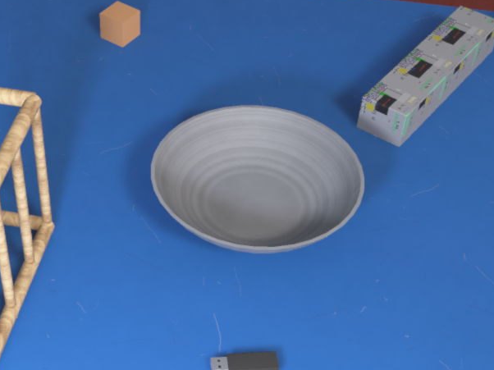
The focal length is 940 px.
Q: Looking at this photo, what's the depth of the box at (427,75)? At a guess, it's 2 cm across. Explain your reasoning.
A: Physical size ≈ 5.4 cm
Opposite edges: (408, 53), (449, 94)
Apparent size = √((449 − 408)² + (94 − 53)²) = 58 px
Distance from the camera = focal length × physical size ÷ apparent size = 940 × 5.4 ÷ 58 = 87.5 cm
